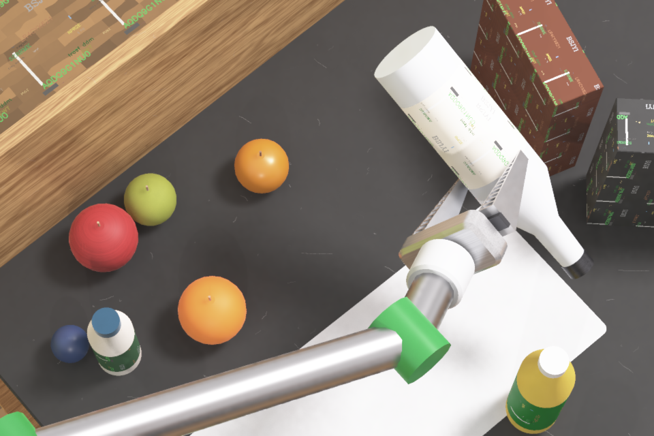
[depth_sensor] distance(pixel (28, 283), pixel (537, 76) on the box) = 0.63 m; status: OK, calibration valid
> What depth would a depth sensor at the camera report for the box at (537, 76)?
~1.65 m.
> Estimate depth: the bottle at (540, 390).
~1.57 m.
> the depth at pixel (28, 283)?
~1.77 m.
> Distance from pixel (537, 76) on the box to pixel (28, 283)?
0.63 m.
